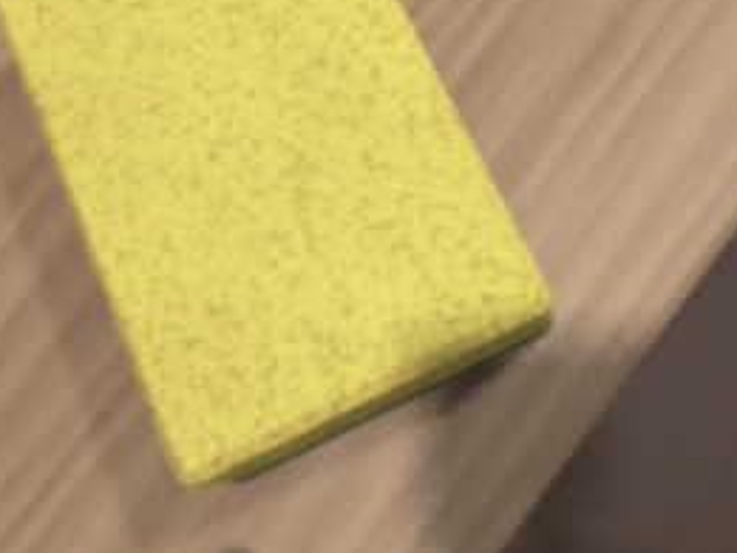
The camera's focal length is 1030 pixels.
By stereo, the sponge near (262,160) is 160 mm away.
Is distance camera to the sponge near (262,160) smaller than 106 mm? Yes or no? No
